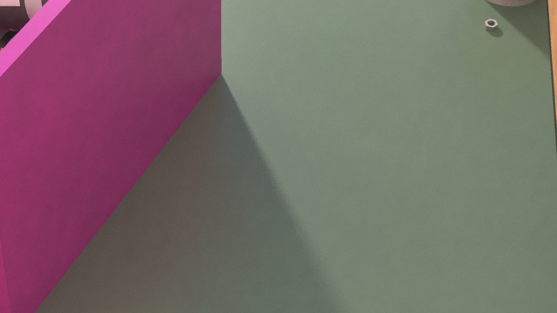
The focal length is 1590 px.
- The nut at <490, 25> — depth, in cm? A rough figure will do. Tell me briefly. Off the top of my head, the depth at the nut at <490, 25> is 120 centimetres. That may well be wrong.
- 131 centimetres, roughly.
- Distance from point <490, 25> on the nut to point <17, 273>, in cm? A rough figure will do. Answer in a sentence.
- I'd say 48 centimetres.
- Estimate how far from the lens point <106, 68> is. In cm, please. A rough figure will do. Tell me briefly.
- 105 centimetres from the camera.
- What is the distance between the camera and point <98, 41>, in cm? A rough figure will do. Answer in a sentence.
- It's 103 centimetres away.
